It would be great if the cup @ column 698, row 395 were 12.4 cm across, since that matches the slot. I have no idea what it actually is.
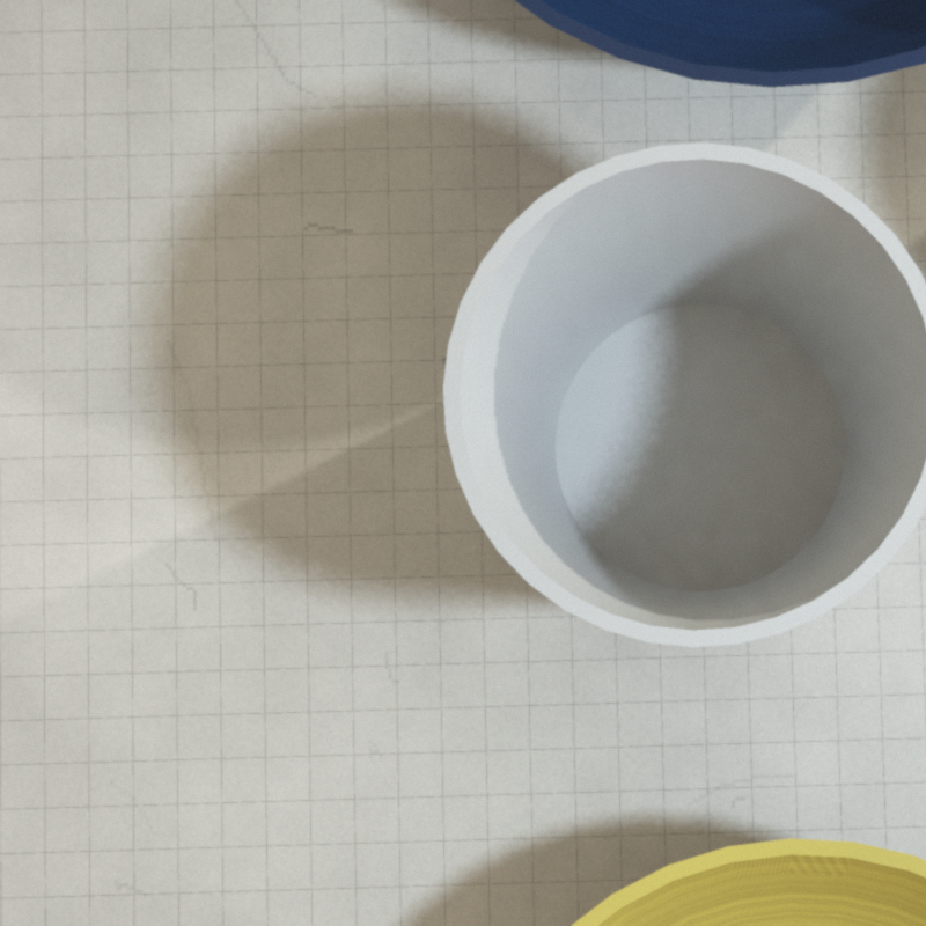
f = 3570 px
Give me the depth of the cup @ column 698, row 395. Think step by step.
Actual size ≈ 9.1 cm
Edge pixels: (471, 281), (924, 507)
Size in the image = √((924 - 471)² + (507 - 281)²) = 506 px
Depth = focal length × actual size / size in the image = 3570 × 9.1 / 506 = 64.2 cm
